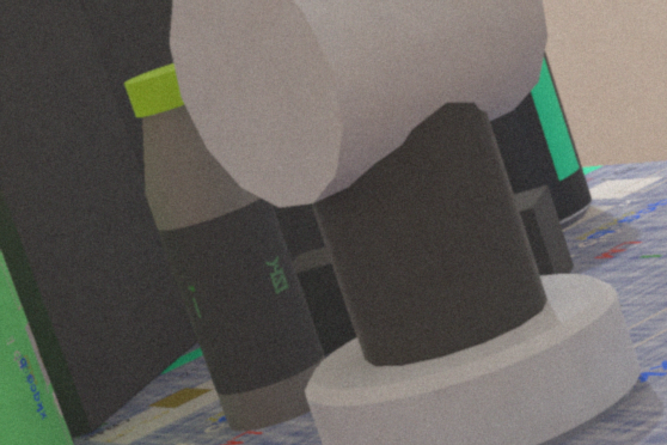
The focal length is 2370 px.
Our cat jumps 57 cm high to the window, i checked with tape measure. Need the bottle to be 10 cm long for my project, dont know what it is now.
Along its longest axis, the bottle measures 14 cm.
